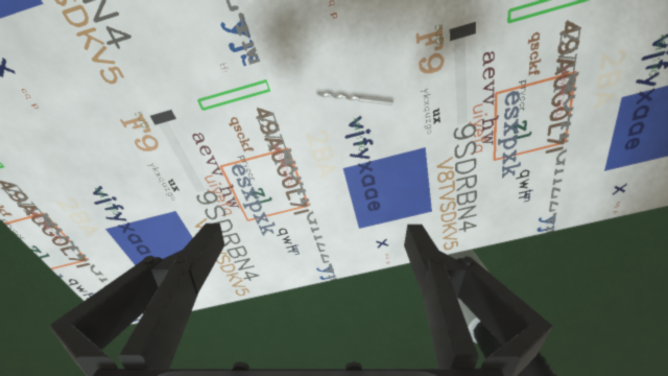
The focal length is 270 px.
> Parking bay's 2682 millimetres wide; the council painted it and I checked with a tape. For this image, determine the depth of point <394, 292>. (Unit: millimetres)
The range from the camera to point <394, 292> is 1392 millimetres.
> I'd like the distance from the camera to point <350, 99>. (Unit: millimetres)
The camera sees point <350, 99> at a depth of 279 millimetres.
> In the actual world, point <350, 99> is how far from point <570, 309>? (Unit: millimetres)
The segment joining point <350, 99> and point <570, 309> has a length of 1956 millimetres.
